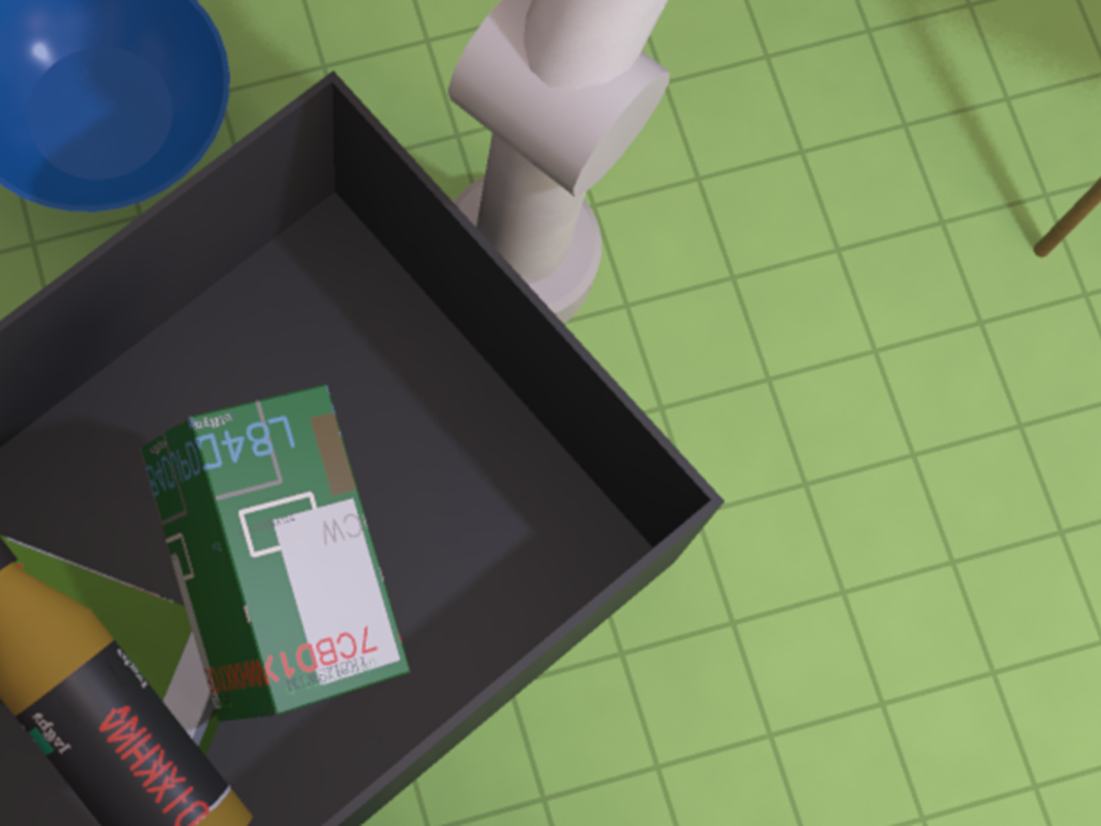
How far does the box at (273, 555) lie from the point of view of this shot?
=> 28 in.
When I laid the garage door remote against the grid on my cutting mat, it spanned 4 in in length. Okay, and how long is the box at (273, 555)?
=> 5 in.
